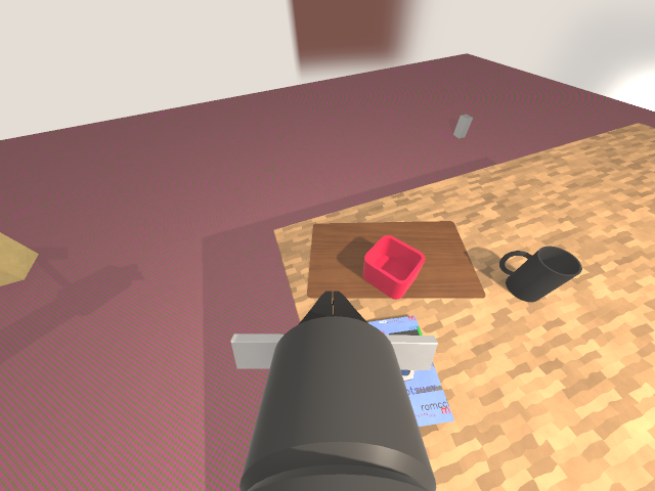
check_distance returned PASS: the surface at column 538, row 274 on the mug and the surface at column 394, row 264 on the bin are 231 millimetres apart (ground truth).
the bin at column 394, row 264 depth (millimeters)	479
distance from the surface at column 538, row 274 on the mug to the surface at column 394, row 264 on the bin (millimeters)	231
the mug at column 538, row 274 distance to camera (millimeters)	370
